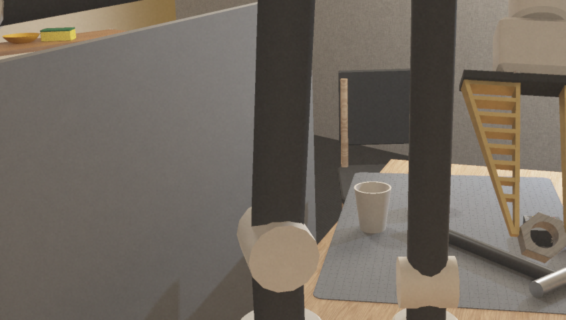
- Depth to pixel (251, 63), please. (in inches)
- 60.6 inches
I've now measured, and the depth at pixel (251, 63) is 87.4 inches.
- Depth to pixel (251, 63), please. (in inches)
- 87.4 inches
